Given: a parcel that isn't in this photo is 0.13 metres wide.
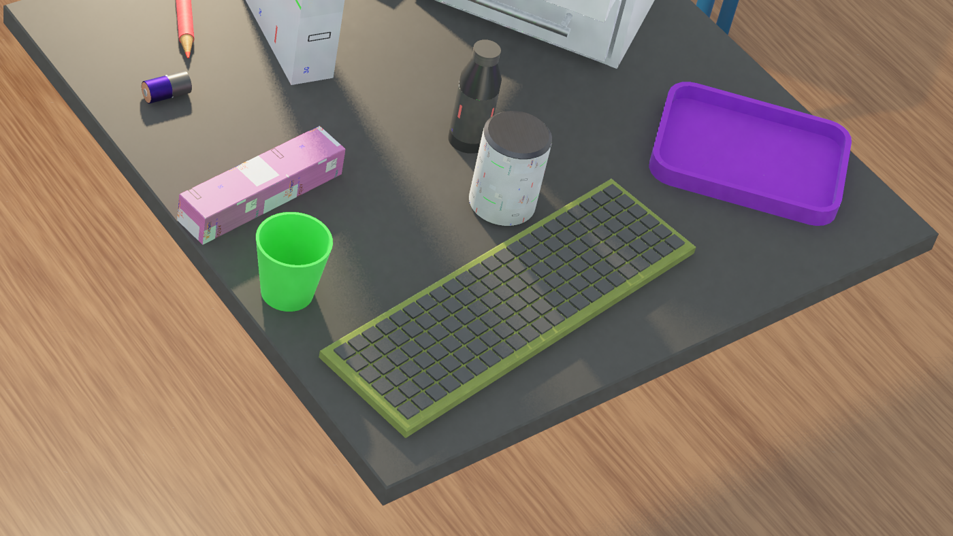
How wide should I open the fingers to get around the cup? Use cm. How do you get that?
Depth ≈ 216.2 cm
Endpoints: (258, 261), (326, 261)
Size in the image = 326 - 258 = 68 px
Focal length ≈ 2160 px
True size = depth · size in the image / focal length = 216.2 · 68 / 2160 = 6.8 cm
